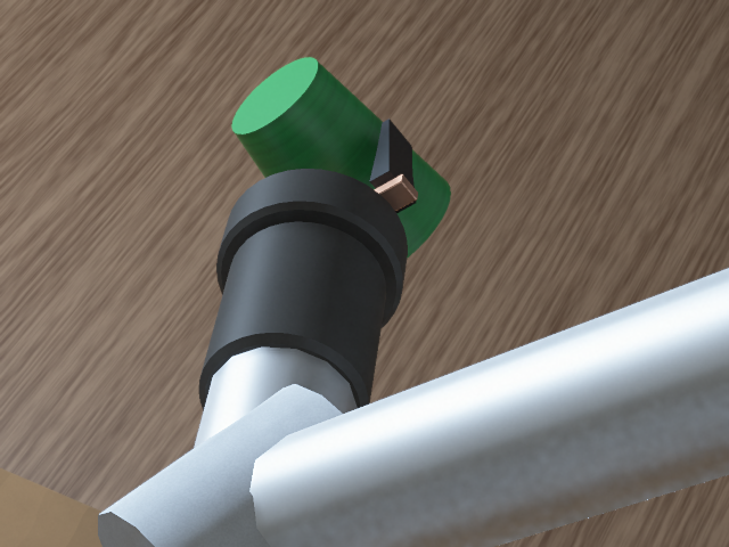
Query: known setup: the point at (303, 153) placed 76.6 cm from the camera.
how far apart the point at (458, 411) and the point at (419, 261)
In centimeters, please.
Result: 199.1 cm
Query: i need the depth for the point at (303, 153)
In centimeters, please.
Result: 76.6 cm
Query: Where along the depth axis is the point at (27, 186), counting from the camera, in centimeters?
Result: 265.7 cm
